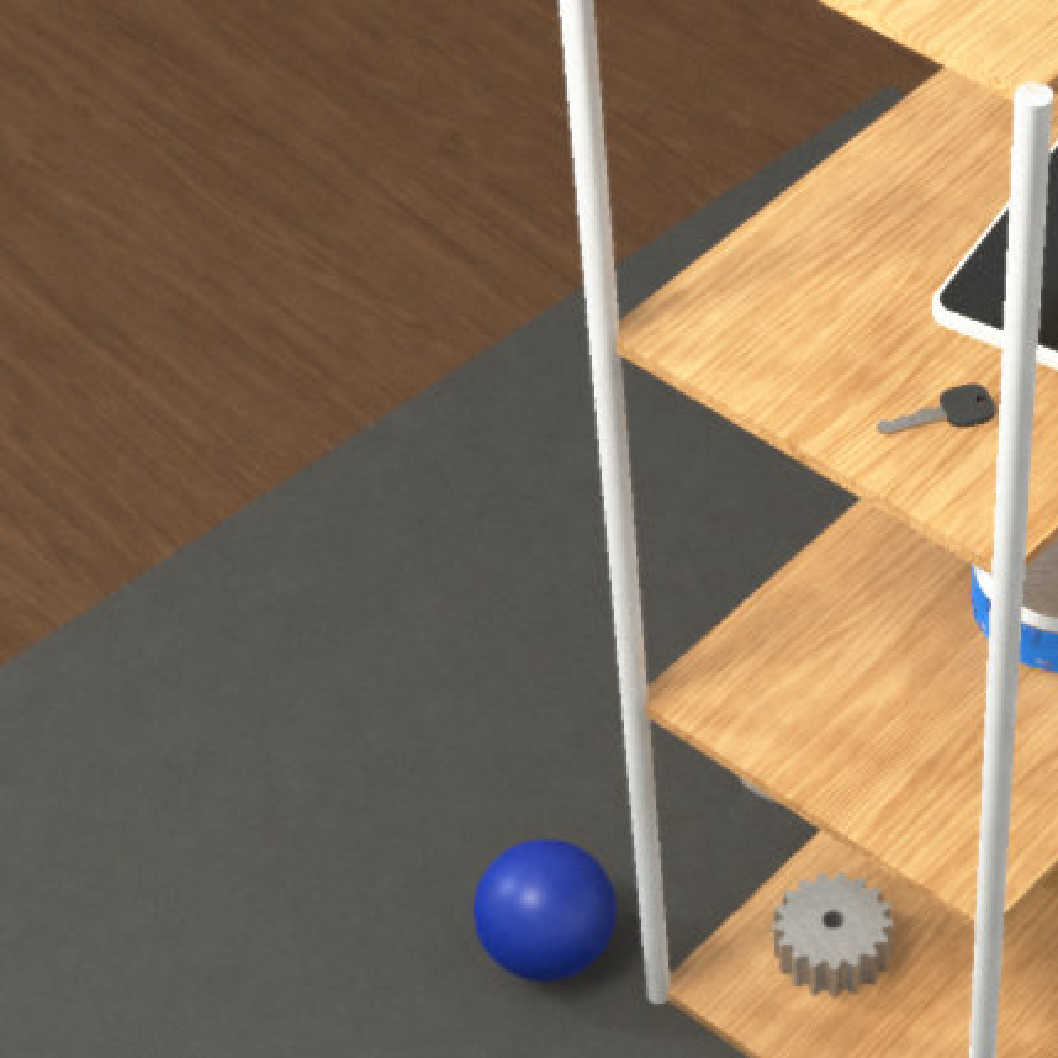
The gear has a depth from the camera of 1.47 m.
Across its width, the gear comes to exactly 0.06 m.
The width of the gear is 0.06 m.
